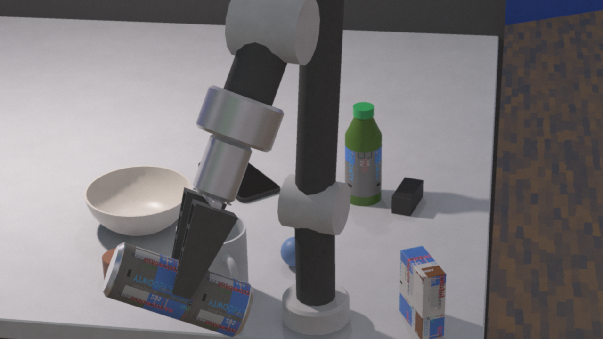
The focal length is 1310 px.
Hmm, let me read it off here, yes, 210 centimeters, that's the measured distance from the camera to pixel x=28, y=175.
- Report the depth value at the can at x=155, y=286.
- Approx. 126.5 centimeters.
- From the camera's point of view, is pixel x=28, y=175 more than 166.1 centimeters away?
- Yep.
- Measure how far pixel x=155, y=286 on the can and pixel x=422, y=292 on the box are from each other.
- Approx. 48 centimeters.
